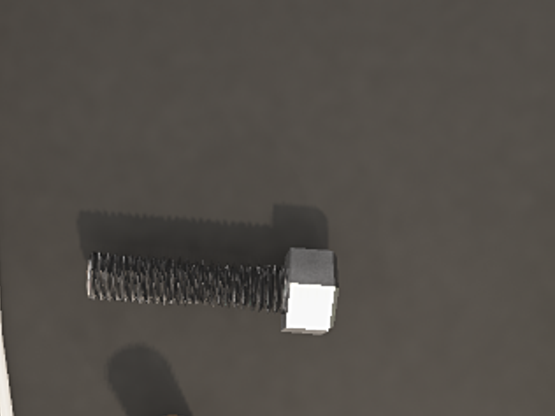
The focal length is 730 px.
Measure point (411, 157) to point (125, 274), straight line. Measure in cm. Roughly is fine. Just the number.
10
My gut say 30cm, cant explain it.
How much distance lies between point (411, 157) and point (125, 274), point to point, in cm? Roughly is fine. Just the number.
10
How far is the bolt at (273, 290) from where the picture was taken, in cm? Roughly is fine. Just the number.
23
